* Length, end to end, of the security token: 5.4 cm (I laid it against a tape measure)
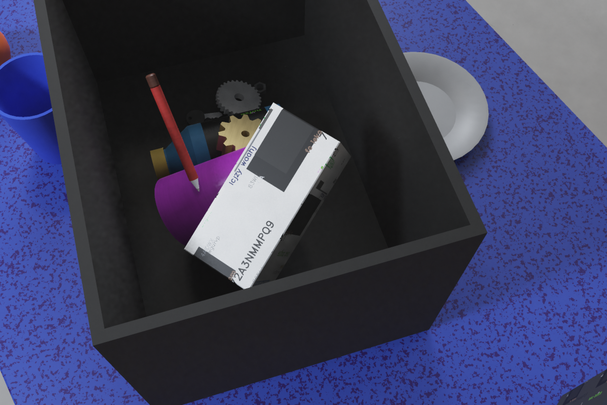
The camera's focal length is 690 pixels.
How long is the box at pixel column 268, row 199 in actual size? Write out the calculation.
Depth ≈ 50.7 cm
Edge pixels: (223, 275), (313, 126)
Span in pixels = sqrt((313 - 223)^2 + (275 - 126)^2) = 174 px
Actual span = depth * span in pixels / focal length = 50.7 * 174 / 690 = 12.8 cm
